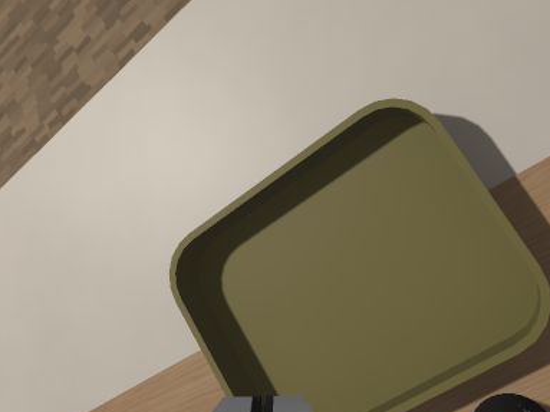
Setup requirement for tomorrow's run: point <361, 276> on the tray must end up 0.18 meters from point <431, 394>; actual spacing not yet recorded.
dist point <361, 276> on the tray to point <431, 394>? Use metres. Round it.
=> ~0.08 meters
